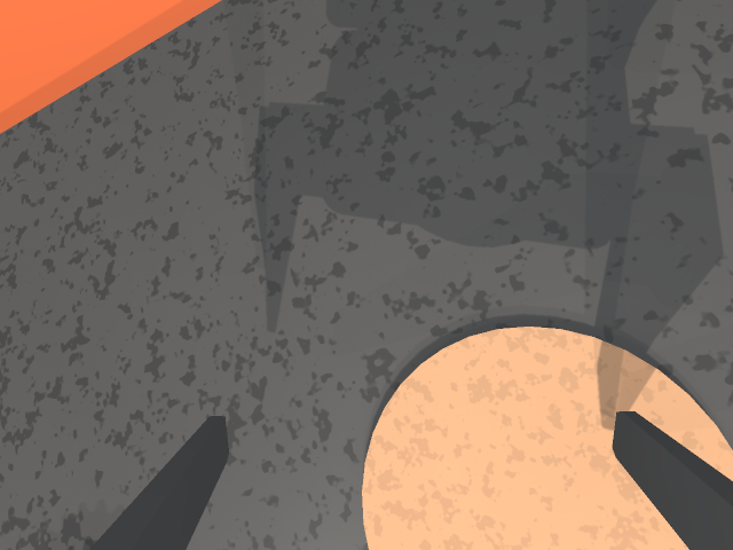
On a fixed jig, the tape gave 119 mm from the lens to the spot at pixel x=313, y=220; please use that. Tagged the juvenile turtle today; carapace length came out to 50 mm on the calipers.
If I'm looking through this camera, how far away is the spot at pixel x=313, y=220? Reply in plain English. It's 119 mm, as stated.
